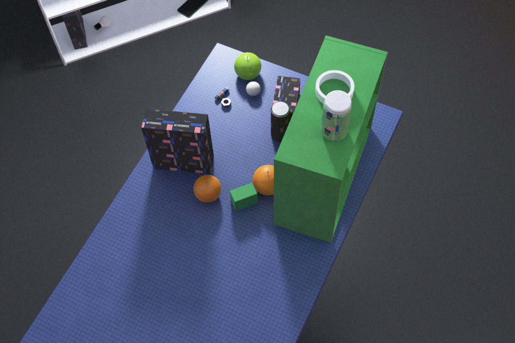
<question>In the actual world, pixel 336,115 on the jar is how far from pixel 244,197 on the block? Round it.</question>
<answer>About 45 cm apart.</answer>
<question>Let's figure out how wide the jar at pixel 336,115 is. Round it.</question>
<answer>Maybe 6 cm.</answer>
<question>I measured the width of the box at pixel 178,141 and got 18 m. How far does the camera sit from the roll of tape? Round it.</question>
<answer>170 cm, roughly.</answer>
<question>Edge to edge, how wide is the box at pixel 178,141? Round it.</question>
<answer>It looks closer to 18 cm, so I'd double-check that 18 m.</answer>
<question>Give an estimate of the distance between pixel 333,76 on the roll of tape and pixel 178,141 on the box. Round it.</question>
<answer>They're about 44 cm apart.</answer>
